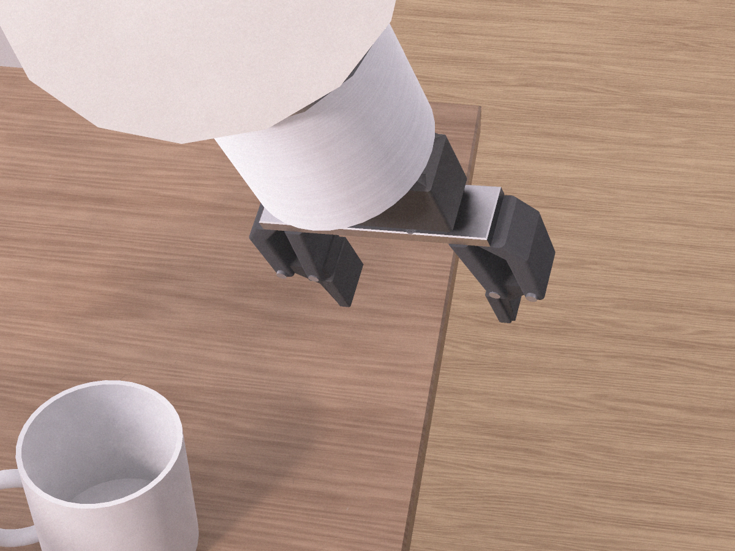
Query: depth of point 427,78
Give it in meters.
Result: 2.63m, roughly.
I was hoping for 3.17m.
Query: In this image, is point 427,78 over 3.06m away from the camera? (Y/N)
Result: N.
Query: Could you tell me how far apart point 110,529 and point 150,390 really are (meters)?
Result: 0.08m or so.
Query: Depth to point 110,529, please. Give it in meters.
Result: Point 110,529 sits about 0.76m away.
